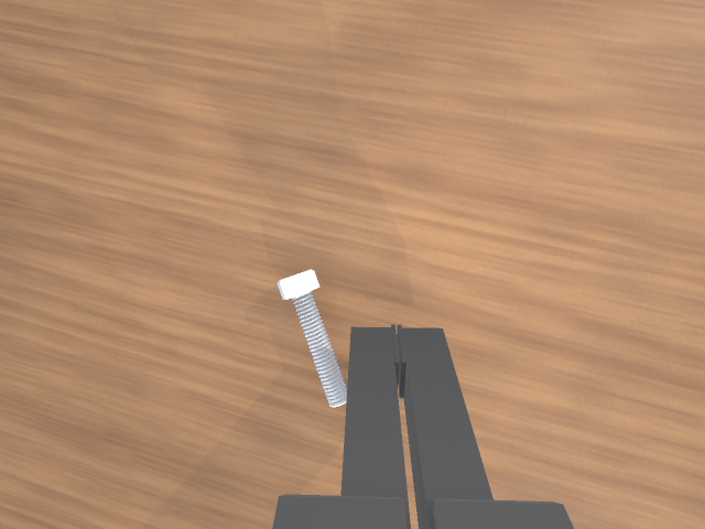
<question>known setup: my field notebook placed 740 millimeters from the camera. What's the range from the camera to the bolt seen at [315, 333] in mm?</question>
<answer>approximately 128 millimeters</answer>
